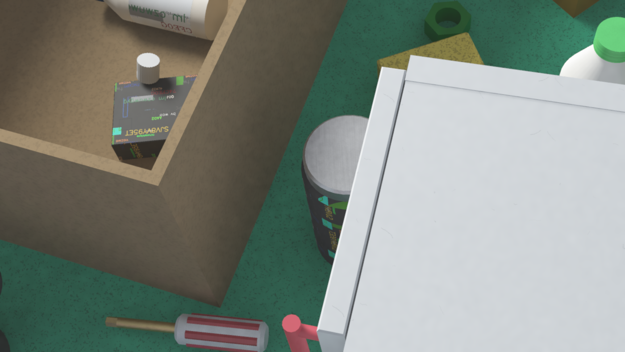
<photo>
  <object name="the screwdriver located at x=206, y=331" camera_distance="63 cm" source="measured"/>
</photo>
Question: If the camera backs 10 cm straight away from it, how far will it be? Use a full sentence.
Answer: Going by the figure you gave, it's 73 cm.

